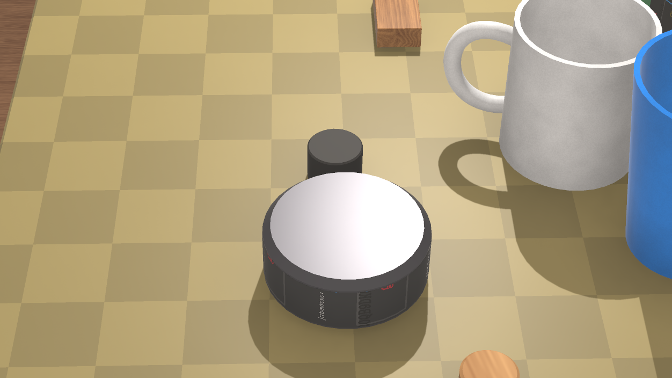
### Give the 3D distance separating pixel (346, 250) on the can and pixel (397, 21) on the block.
roughly 0.225 meters

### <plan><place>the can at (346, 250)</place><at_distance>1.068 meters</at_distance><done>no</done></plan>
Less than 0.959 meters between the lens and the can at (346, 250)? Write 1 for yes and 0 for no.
1

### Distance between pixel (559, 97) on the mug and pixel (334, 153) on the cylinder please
roughly 0.124 meters

